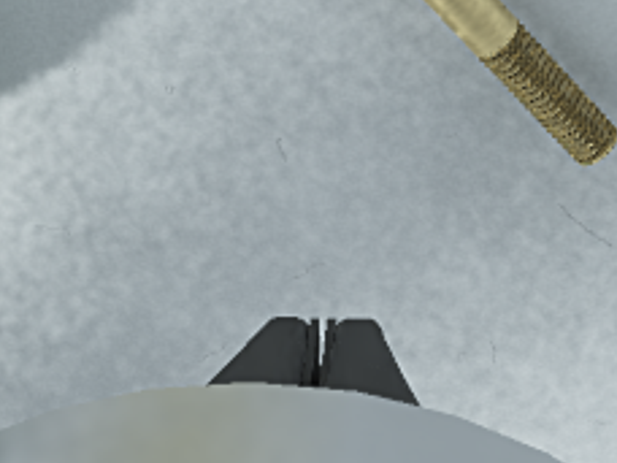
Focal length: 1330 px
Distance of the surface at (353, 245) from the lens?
It's about 223 millimetres away.

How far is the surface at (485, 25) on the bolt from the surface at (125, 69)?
About 59 millimetres.

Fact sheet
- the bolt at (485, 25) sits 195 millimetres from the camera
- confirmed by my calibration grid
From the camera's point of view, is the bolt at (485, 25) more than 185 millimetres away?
yes

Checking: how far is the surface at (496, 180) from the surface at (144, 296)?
It comes to 74 millimetres.

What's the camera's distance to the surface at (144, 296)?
The depth is 258 millimetres.

